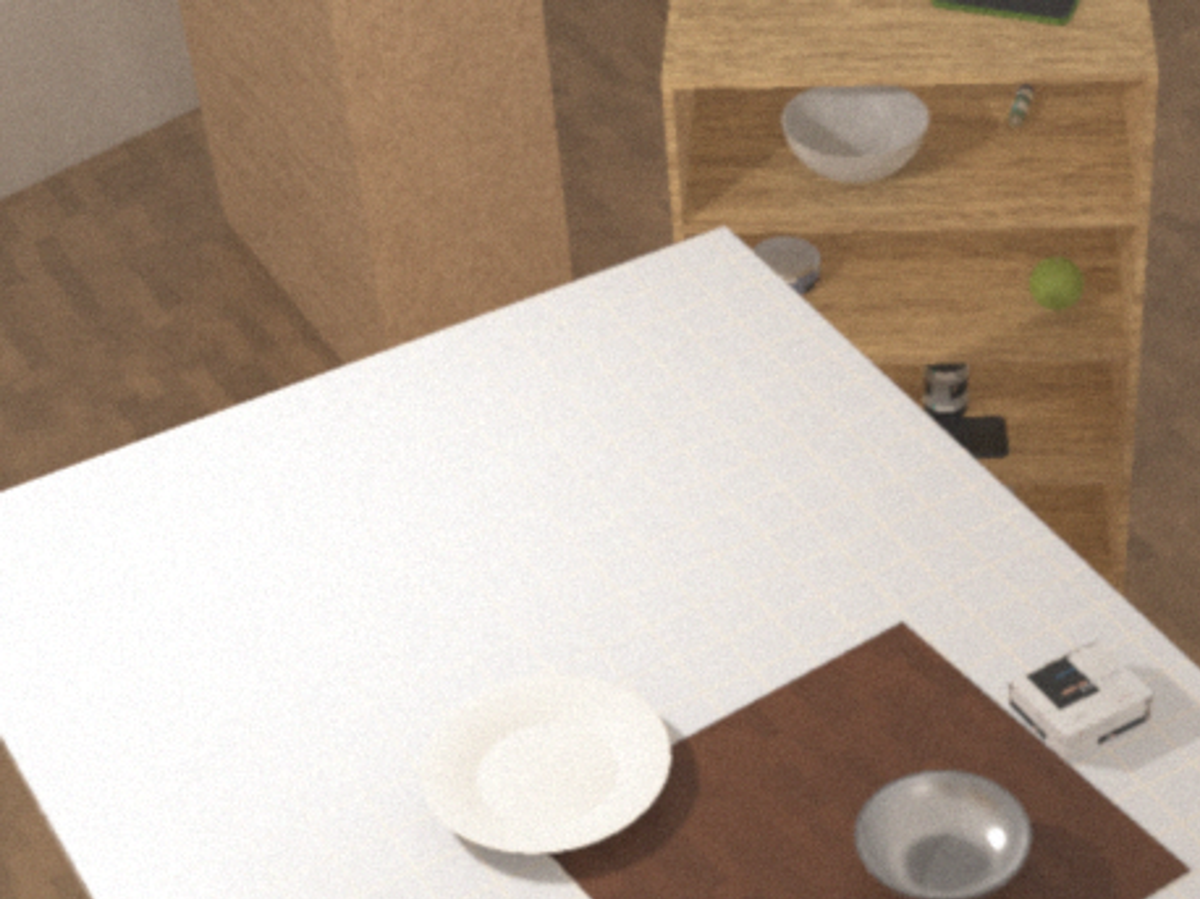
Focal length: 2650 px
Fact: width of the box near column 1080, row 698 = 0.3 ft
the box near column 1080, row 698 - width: 0.3 ft.
